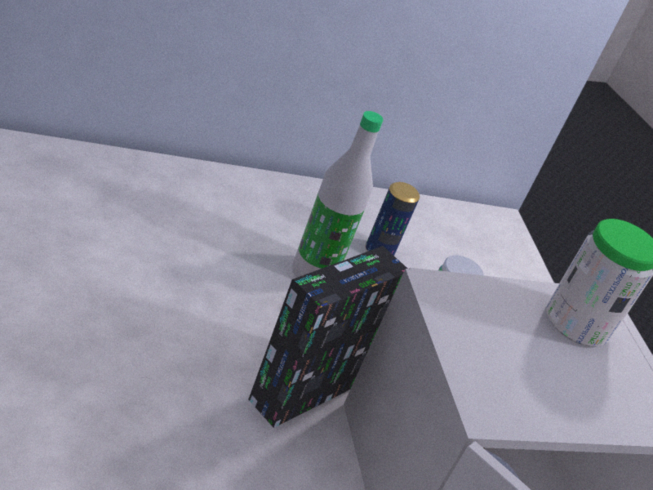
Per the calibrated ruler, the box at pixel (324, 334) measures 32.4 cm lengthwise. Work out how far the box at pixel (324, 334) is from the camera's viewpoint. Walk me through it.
Actual size ≈ 32.4 cm (your figure)
Edge pixels: (277, 425), (358, 255)
Size in the image = √((358 - 277)² + (425 - 255)²) = 188 px
Focal length ≈ 950 px
Distance from the camera = focal length × actual size / size in the image = 950 × 32.4 / 188 = 163.7 cm
